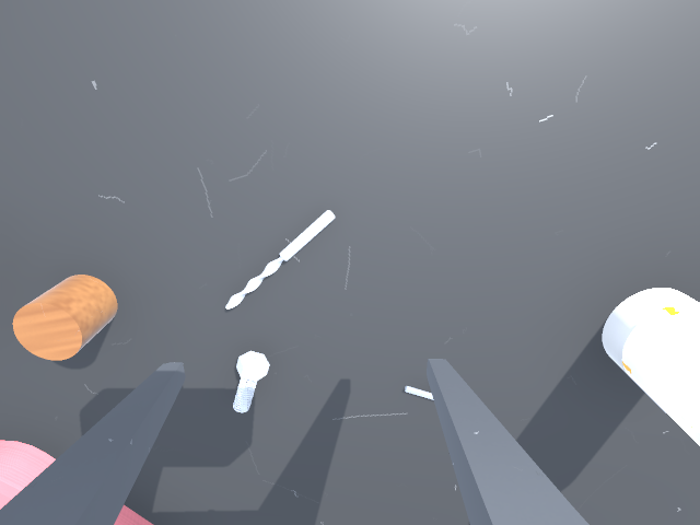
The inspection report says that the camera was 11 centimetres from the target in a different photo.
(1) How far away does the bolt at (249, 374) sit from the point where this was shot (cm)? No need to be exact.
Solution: approx. 18 centimetres
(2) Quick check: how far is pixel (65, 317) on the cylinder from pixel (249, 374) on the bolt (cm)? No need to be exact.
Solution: approx. 7 centimetres
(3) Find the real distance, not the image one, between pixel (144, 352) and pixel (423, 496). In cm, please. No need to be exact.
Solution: approx. 17 centimetres
